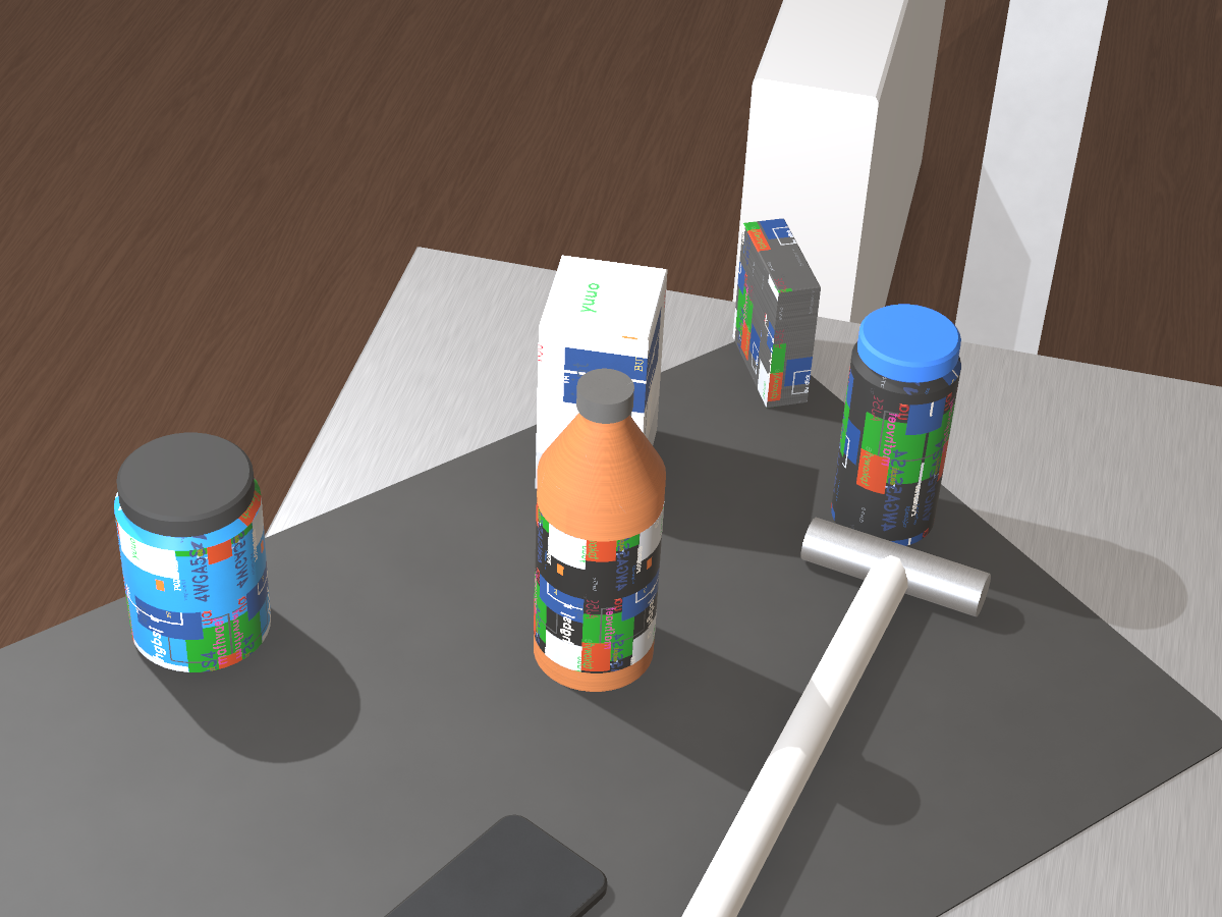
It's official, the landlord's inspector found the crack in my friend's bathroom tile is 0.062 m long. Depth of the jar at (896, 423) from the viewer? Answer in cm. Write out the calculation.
Real span ≈ 6.3 cm
Endpoints: (843, 413), (949, 432)
Apparent span = √((949 − 843)² + (432 − 413)²) = 108 px
Focal length ≈ 2320 px
Depth = focal length × real span ÷ apparent span = 2320 × 6.3 ÷ 108 = 135.3 cm
